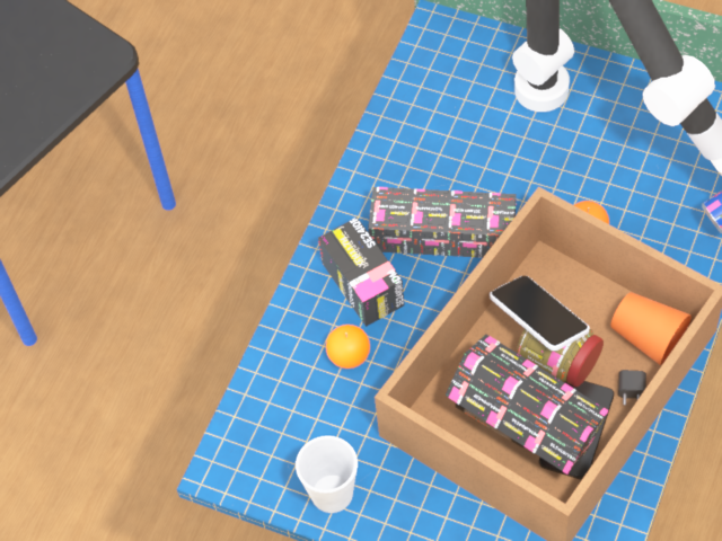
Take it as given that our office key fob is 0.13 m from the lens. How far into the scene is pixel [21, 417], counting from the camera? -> 3.07 m
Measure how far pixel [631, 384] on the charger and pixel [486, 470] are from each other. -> 0.27 m
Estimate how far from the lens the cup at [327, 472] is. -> 2.3 m
